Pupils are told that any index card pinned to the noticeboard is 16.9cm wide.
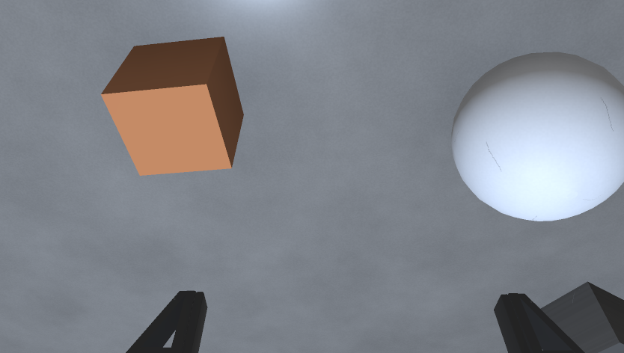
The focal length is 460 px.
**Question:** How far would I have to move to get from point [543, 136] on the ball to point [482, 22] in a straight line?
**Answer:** approx 5.2cm

